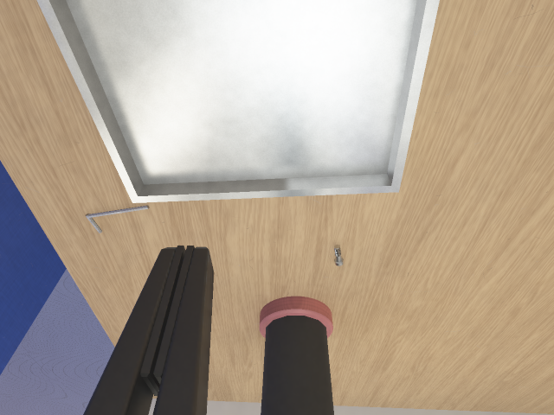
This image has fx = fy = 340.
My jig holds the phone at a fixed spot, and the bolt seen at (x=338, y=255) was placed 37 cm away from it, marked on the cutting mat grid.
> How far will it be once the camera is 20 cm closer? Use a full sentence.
It works out to 17 cm.
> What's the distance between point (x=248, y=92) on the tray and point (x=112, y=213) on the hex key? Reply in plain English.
Straight-line distance, point (x=248, y=92) on the tray to point (x=112, y=213) on the hex key: 19.5 cm.
